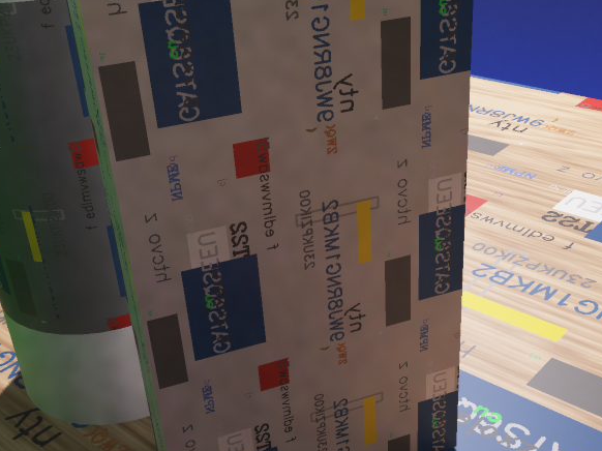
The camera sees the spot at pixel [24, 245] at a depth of 0.265 m.
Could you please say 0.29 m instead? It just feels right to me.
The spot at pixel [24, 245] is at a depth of 0.265 m.
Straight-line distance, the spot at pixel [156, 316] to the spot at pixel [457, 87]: 0.097 m.
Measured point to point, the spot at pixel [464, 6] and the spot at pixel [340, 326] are 0.093 m apart.
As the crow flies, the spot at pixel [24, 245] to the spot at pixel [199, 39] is 0.113 m.
